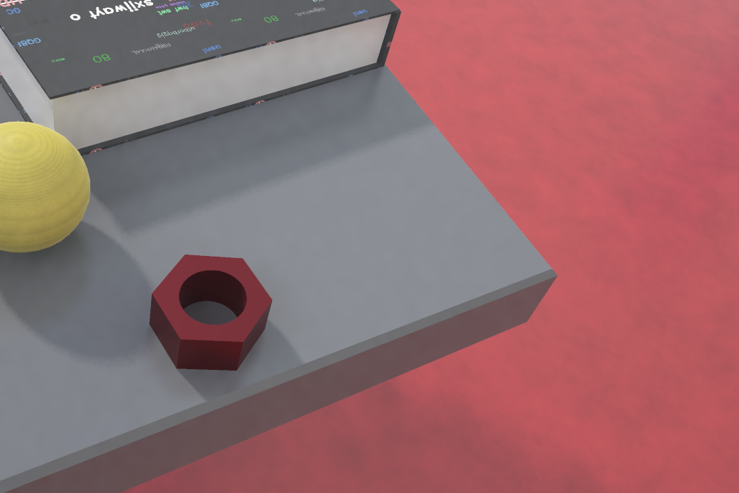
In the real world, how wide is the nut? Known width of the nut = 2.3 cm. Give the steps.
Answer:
True size = 2.3 cm (your figure)
There's nothing to calculate: the width is 2.3 cm.
